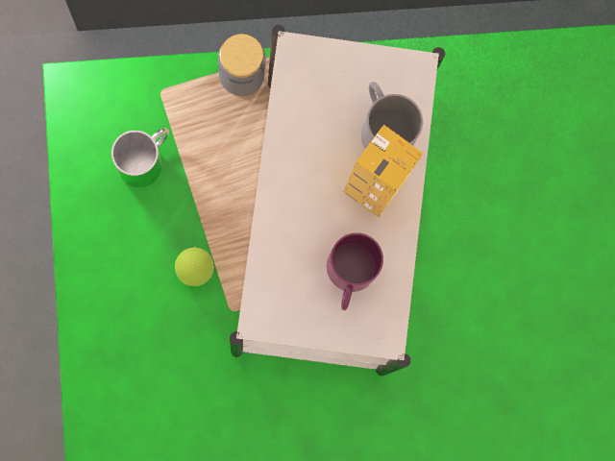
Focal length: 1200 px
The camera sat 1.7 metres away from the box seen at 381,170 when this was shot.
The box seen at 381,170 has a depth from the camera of 1.7 metres.
